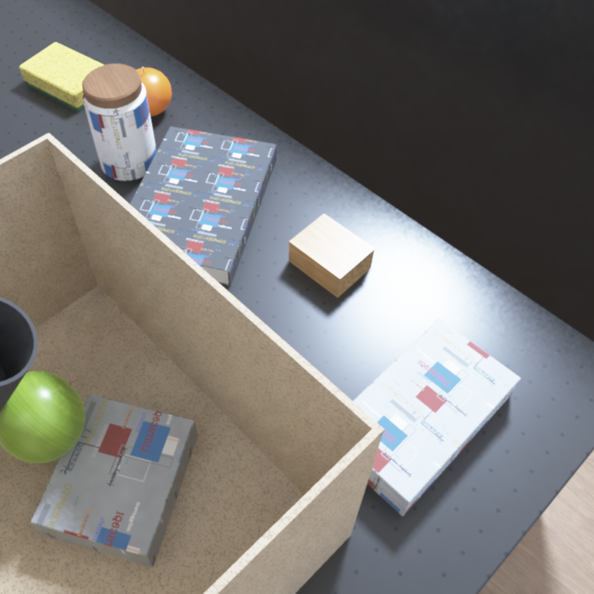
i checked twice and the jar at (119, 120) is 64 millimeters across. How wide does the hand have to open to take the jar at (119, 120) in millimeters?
64 millimeters

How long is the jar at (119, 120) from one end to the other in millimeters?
126 millimeters

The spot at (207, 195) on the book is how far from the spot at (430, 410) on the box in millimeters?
320 millimeters

